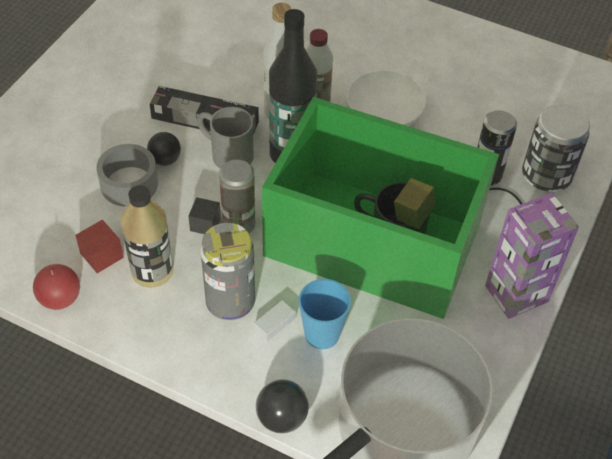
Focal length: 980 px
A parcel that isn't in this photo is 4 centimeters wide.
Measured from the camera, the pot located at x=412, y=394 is 141 centimeters away.
